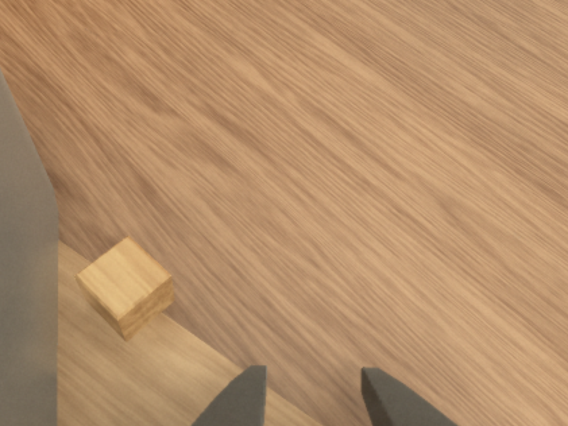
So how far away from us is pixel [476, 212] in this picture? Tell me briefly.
Depth: 20.4 cm.
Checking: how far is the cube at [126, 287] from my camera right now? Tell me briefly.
I'd estimate 14.2 cm.
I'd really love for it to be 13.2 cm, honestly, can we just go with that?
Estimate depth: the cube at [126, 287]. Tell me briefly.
14.2 cm from the camera.
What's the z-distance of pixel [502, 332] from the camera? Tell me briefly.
Maybe 17.4 cm.
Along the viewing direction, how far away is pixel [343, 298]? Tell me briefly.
That's 17.3 cm.
